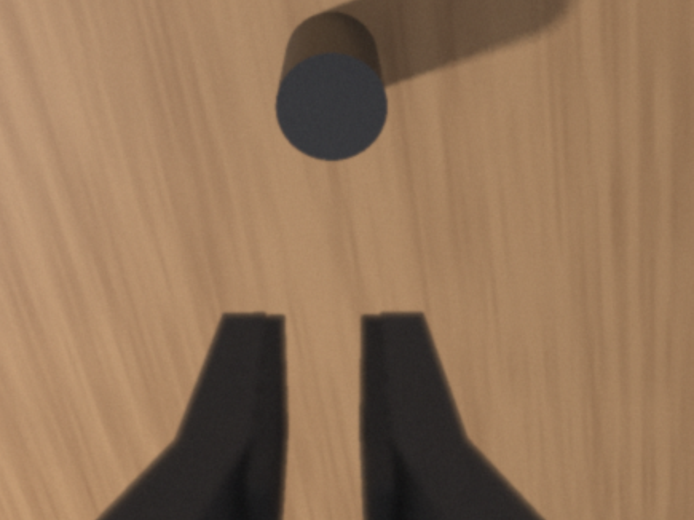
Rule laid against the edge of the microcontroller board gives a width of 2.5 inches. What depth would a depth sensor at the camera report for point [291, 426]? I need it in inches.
11.6 inches.
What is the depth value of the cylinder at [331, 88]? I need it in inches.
7.6 inches.
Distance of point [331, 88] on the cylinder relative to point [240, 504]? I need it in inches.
5.2 inches.
